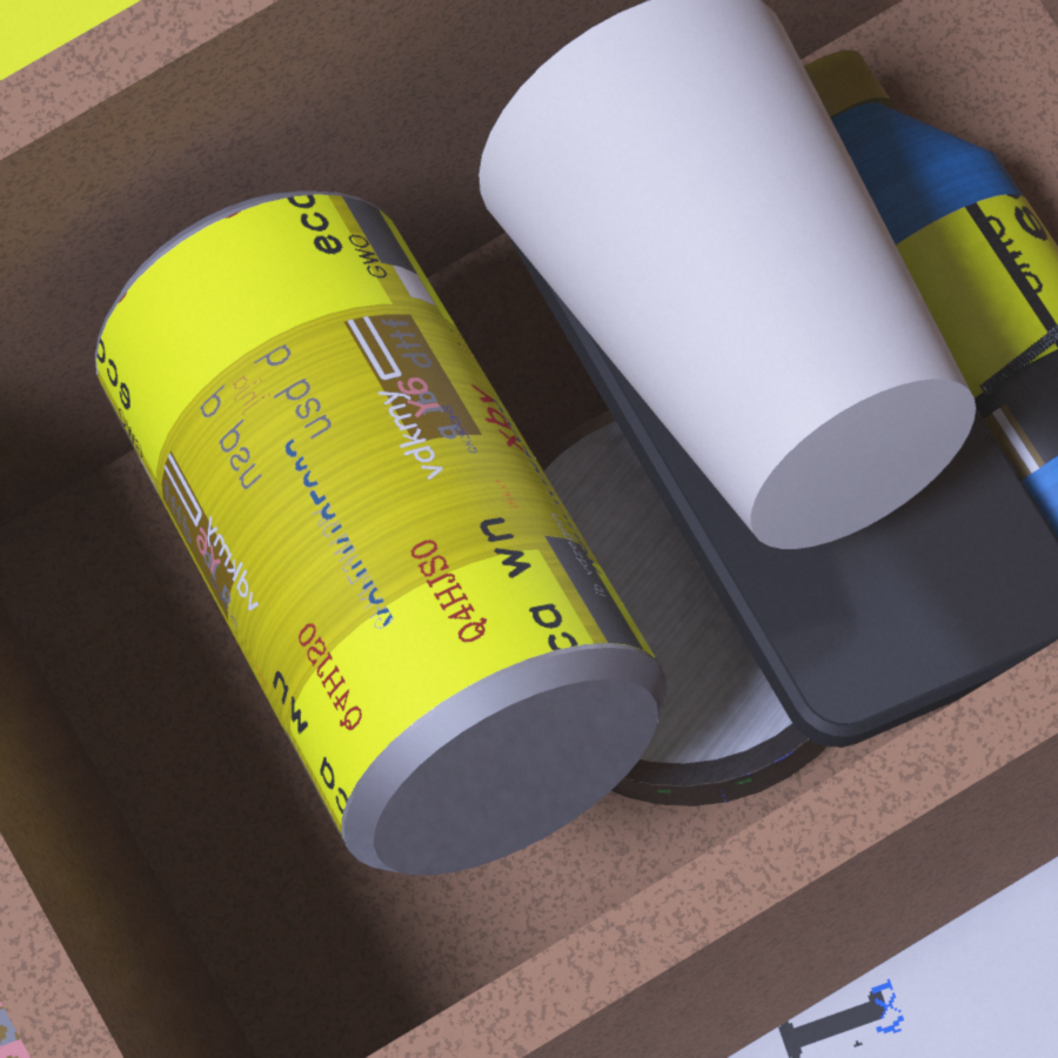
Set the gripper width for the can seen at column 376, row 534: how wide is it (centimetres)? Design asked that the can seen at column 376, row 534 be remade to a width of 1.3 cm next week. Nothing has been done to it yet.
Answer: About 6.4cm.
